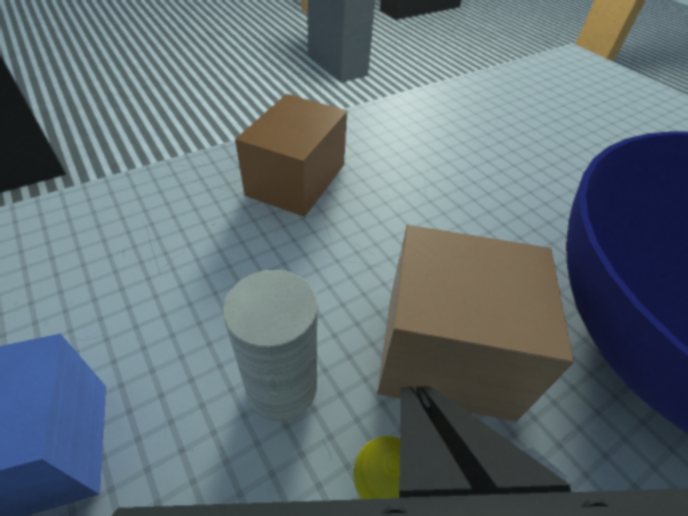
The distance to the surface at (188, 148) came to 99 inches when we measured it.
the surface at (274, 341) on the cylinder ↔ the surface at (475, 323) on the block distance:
4 inches
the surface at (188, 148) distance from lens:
99 inches
